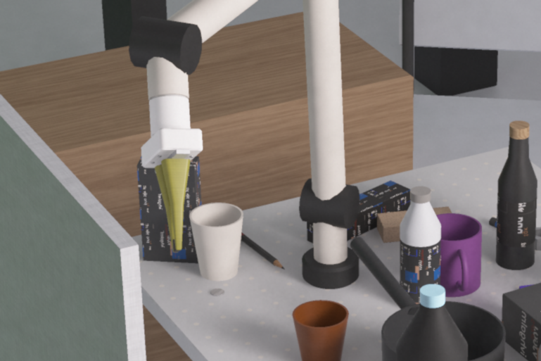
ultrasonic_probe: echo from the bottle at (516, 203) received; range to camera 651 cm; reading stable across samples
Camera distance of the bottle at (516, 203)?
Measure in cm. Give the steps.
Distance = 651.0 cm (as stated)
Answer: 651.0 cm
